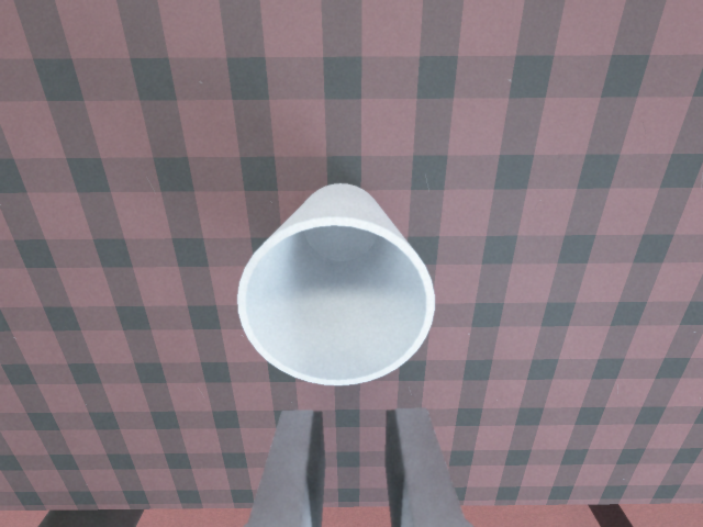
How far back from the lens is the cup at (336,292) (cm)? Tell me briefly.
It's roughly 21.9 centimeters from the lens.

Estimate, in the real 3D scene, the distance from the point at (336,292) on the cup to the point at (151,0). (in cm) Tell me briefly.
Straight line: 18.4 centimeters.

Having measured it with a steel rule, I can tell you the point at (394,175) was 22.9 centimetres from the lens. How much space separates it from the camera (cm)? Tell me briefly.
It's 22.9 centimeters away.

